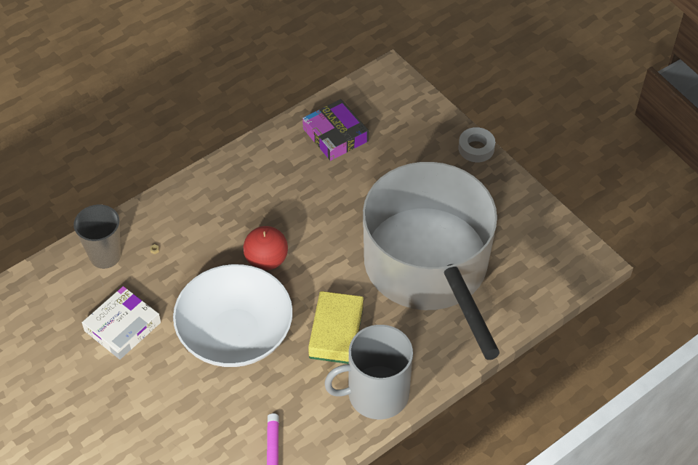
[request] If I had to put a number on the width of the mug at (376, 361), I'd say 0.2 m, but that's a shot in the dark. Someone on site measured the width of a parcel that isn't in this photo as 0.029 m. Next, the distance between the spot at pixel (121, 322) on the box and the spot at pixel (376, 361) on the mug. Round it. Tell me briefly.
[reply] ~0.4 m
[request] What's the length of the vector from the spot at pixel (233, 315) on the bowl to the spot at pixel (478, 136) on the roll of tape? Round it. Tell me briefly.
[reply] 0.5 m
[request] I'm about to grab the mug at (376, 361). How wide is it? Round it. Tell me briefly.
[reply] I'd estimate 0.1 m.
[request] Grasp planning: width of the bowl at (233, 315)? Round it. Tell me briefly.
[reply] Around 0.2 m across.
